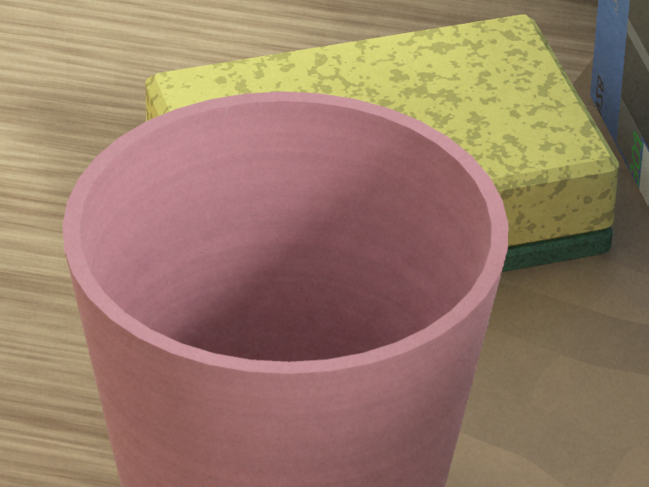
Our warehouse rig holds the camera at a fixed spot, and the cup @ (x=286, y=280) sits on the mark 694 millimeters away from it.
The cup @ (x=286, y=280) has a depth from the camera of 694 millimeters.
